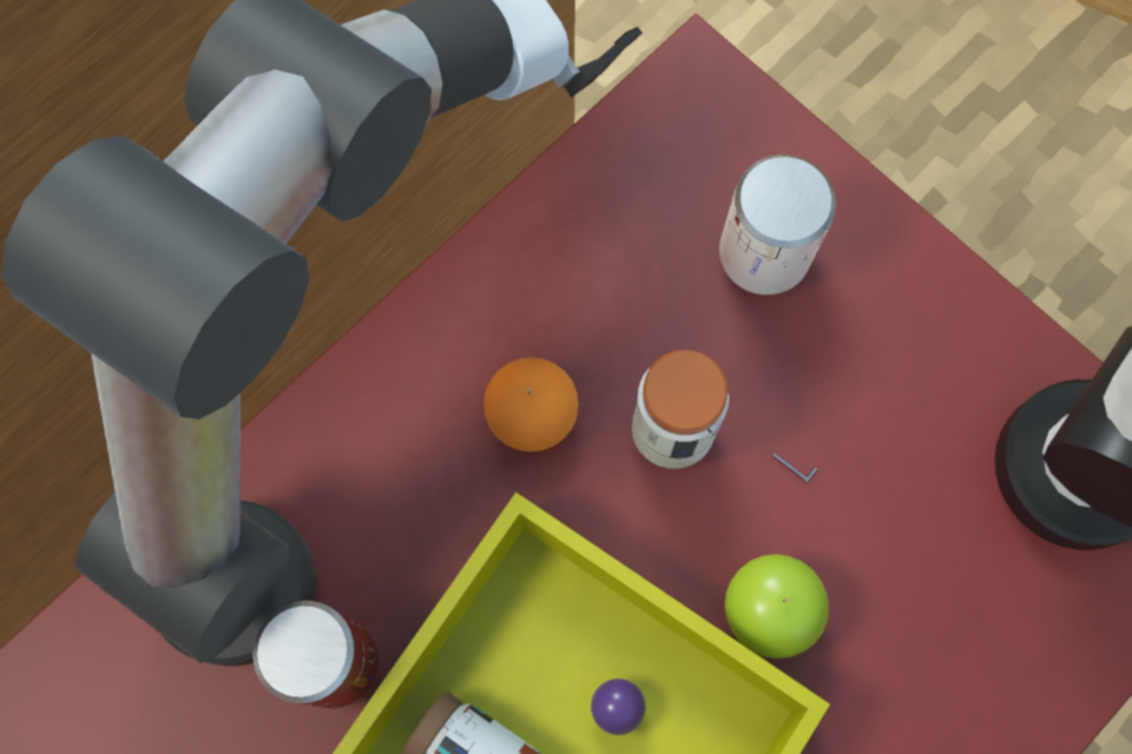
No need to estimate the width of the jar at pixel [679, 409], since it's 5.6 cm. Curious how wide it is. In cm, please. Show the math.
Real size = 5.6 cm (given)
There's nothing to calculate: the width is 5.6 cm.
